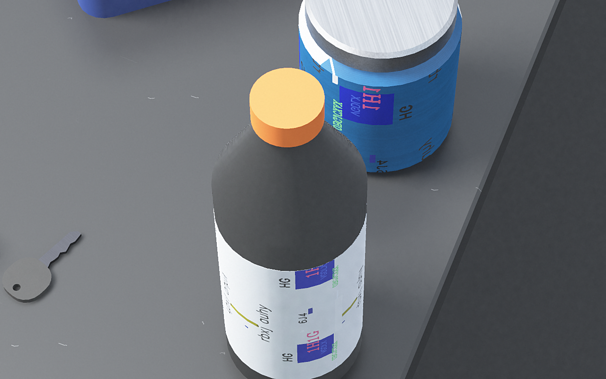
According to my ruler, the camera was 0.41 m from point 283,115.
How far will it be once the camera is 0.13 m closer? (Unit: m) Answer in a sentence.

It works out to 0.28 m.

